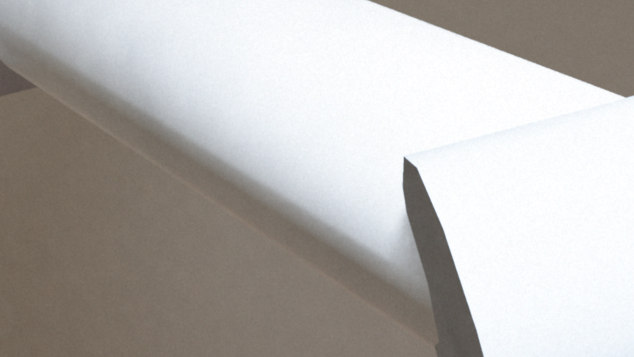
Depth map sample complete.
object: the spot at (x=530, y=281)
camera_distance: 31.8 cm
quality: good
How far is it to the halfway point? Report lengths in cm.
15.9 cm
